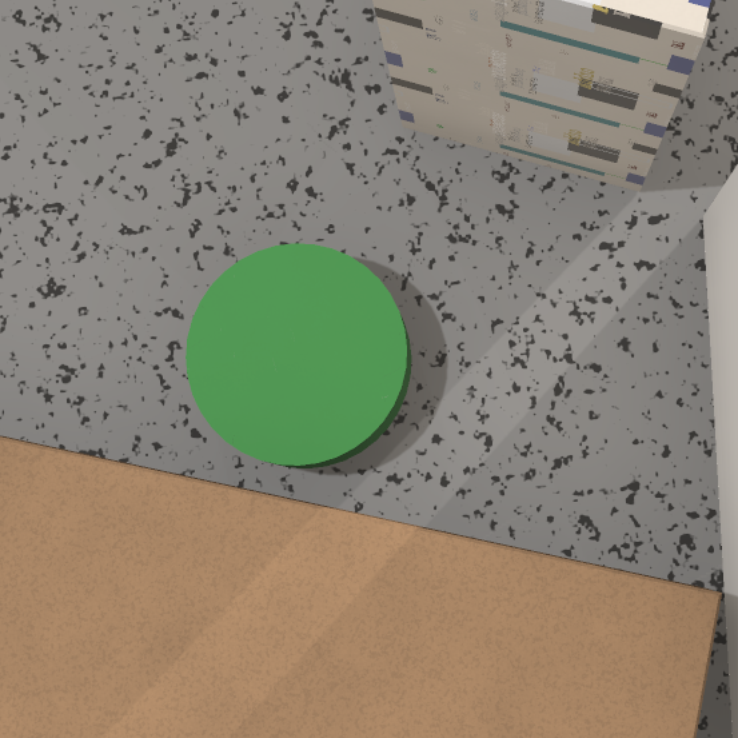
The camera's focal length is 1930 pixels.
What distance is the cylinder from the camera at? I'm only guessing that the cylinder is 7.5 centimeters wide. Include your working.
Actual size: about 6.2 cm
Edge pixels: (199, 406), (396, 308)
Apparent size = sqrt((396 - 199)^2 + (406 - 308)^2) = 220 px
Distance = focal length * actual size / apparent size = 1930 * 6.2 / 220 = 54.4 cm
